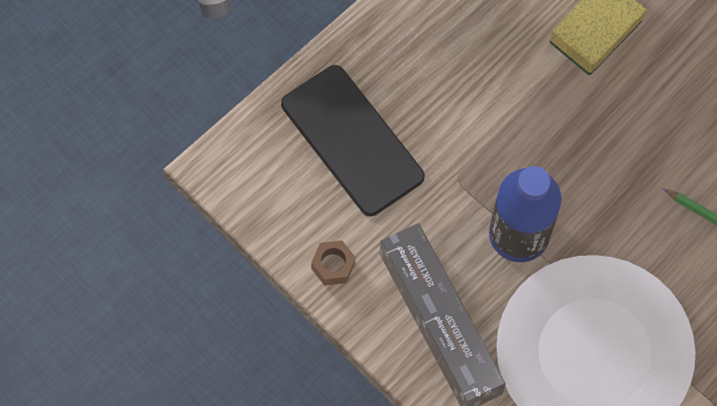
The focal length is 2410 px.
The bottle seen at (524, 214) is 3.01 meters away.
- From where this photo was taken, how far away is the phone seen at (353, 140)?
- approx. 3.19 meters
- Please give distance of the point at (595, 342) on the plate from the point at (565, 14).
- approx. 0.47 meters
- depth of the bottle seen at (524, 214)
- 3.01 meters
